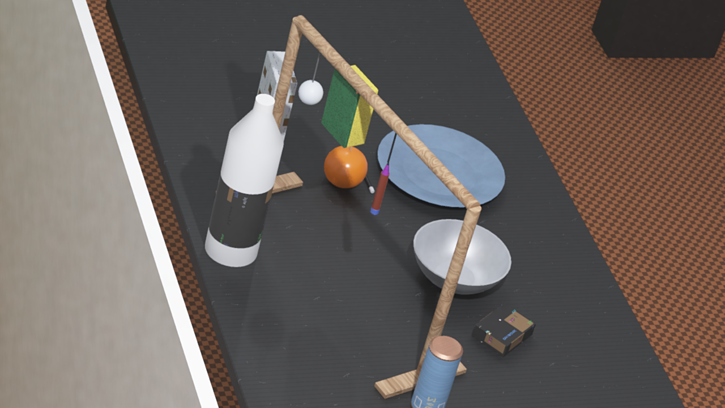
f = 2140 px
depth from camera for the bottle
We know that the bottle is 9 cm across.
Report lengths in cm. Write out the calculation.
Actual span ≈ 9.0 cm (your figure)
Edge pixels: (220, 174), (273, 185)
Span in pixels = √((273 − 220)² + (185 − 174)²) = 54 px
Depth = focal length × actual span ÷ span in pixels = 2140 × 9.0 ÷ 54 = 356.7 cm
